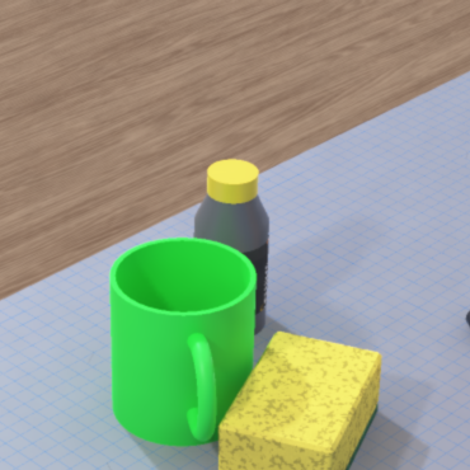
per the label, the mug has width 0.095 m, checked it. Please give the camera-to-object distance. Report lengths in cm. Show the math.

Actual size = 9.5 cm (your figure)
Endpoints: (111, 341), (253, 341)
Size in pixels = 253 - 111 = 142 px
Focal length ~ 1790 px
Depth = focal length * actual size / size in pixels = 1790 * 9.5 / 142 = 119.8 cm
